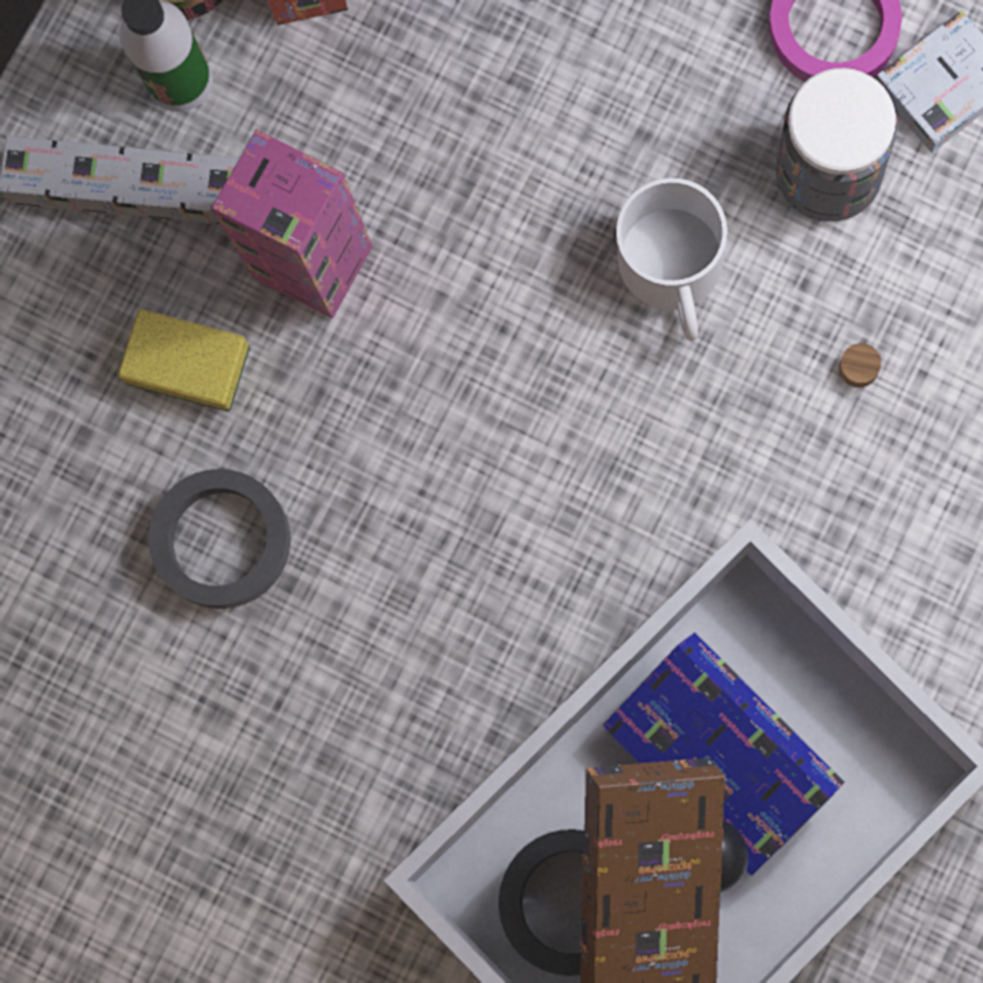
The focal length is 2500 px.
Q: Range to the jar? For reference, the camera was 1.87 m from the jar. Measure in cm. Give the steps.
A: Depth = 187.0 cm (given)
So the depth is 187.0 cm.
